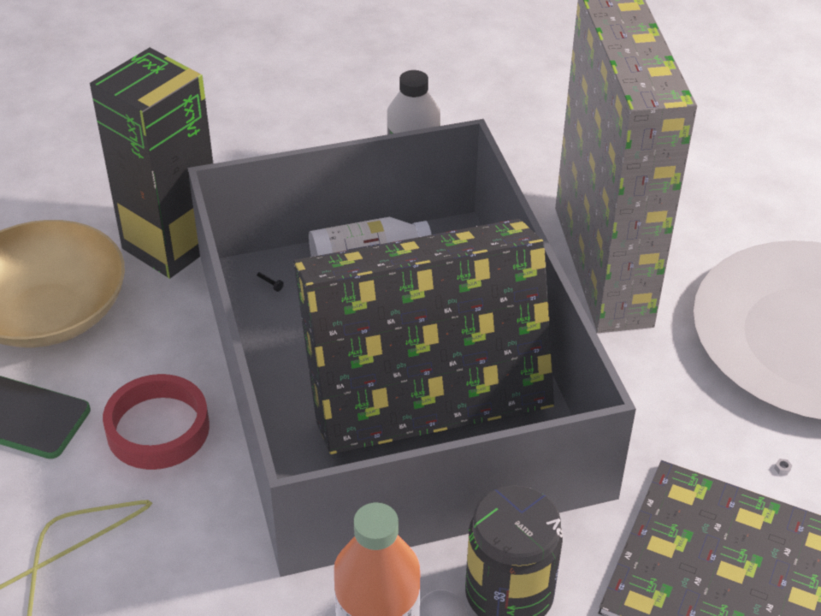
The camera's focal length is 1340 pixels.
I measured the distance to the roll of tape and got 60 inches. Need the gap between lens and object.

60 inches

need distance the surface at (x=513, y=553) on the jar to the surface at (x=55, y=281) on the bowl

30.4 inches

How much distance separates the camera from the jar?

51.4 inches

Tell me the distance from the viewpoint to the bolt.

68.4 inches

